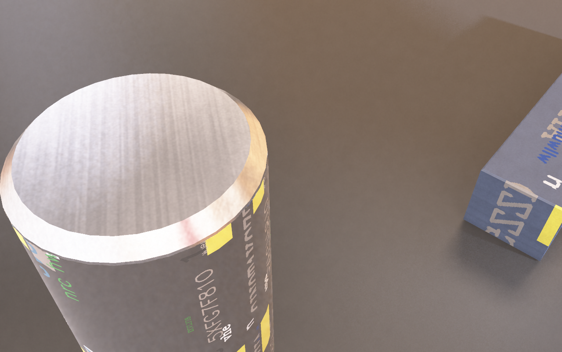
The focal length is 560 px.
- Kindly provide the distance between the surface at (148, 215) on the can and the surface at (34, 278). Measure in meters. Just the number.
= 0.162
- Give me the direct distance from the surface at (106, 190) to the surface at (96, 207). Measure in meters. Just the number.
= 0.005
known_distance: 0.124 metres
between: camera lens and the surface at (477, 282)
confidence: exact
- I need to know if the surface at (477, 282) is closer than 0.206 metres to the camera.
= yes
